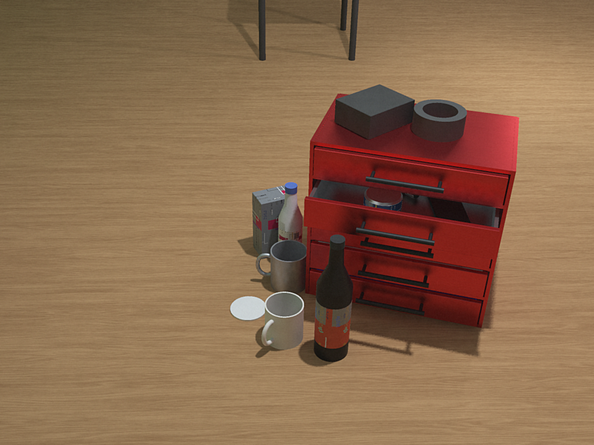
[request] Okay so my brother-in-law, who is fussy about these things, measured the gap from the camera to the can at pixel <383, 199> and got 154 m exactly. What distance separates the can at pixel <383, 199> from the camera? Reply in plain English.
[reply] About 154 cm, going by the photo. Is 154 m a typo?
